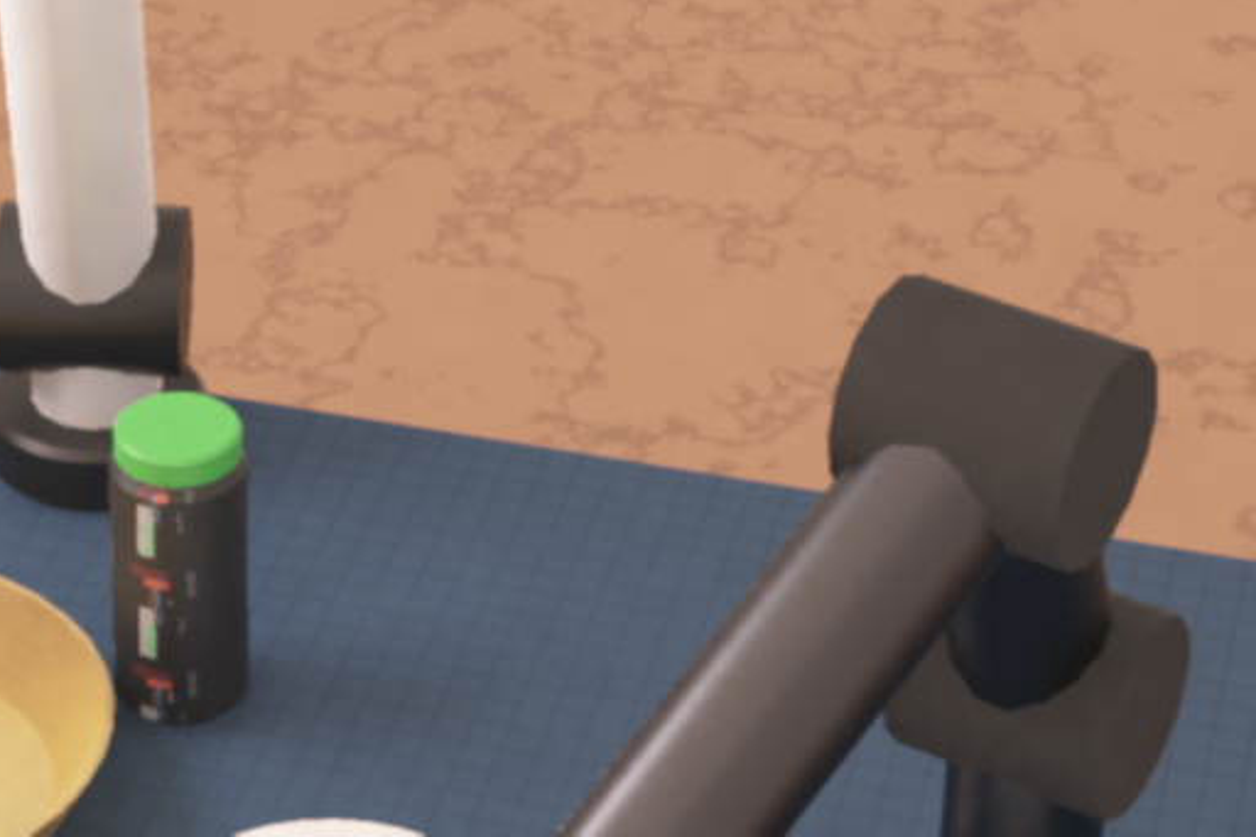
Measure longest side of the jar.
Maybe 0.15 m.
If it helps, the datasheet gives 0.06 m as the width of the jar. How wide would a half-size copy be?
Going by the figure you gave, it's 0.03 m.
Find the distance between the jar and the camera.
It's 2.09 m away.
